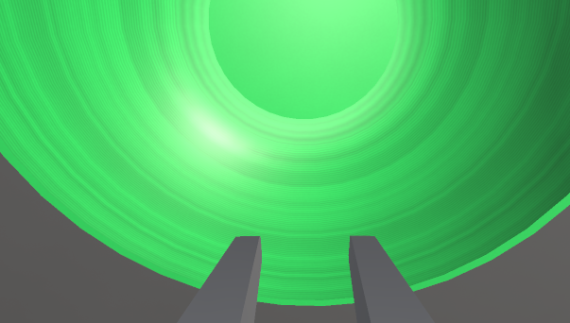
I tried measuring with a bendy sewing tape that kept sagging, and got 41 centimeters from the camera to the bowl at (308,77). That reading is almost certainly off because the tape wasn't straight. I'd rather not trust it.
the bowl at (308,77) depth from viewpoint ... 12 centimeters
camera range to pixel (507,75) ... 9 centimeters
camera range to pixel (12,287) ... 22 centimeters
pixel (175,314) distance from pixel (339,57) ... 19 centimeters
